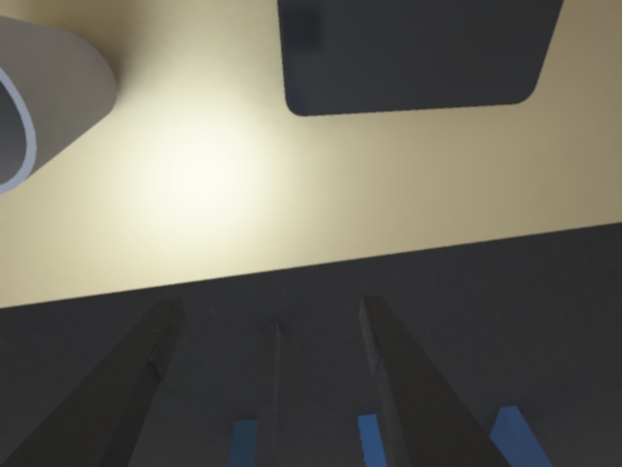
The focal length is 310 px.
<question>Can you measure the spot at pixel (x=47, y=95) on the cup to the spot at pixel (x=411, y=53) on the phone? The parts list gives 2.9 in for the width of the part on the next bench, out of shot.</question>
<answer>6.6 in</answer>
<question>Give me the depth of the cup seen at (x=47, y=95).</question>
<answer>4.5 in</answer>
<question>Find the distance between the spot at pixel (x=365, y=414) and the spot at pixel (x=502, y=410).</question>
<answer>37.8 in</answer>
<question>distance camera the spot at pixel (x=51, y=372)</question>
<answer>66.5 in</answer>
